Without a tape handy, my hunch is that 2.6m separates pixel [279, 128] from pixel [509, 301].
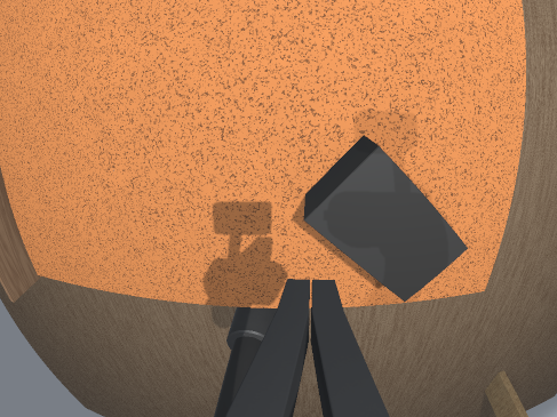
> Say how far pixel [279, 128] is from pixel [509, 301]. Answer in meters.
2.145m
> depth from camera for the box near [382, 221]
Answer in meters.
0.273m
